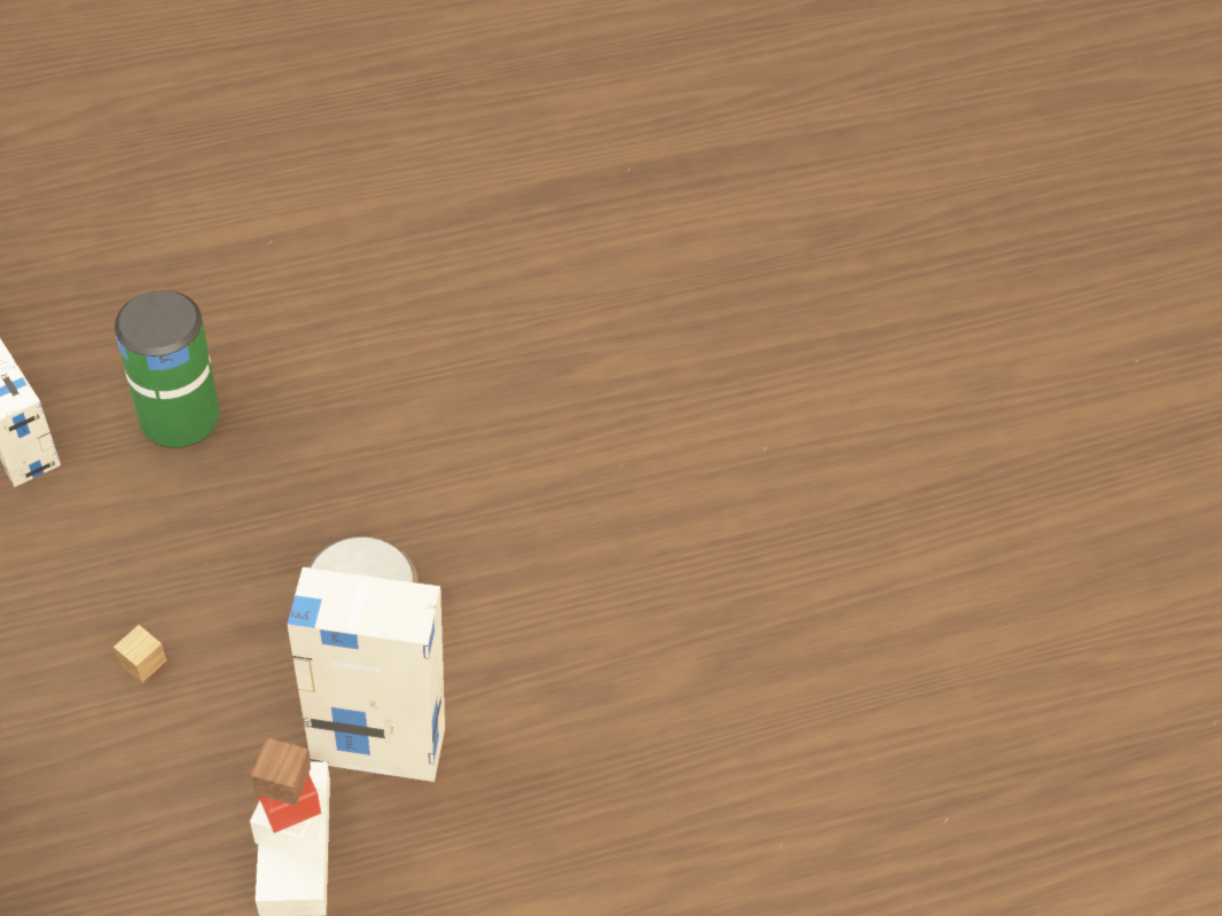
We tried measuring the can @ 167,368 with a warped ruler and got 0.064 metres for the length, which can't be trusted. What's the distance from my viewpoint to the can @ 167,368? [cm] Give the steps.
Real span ≈ 13.0 cm
Edge pixels: (150, 291), (188, 445)
Apparent span = √((188 − 150)² + (445 − 291)²) = 159 px
Focal length ≈ 1690 px
Distance = focal length × real span ÷ apparent span = 1690 × 13.0 ÷ 159 = 138.2 cm
